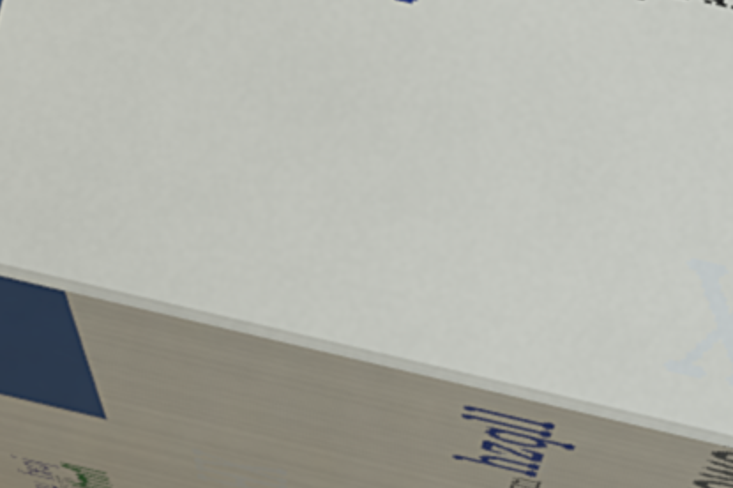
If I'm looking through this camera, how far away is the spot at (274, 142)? 10.5 inches
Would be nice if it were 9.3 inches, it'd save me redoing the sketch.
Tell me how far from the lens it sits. 10.5 inches
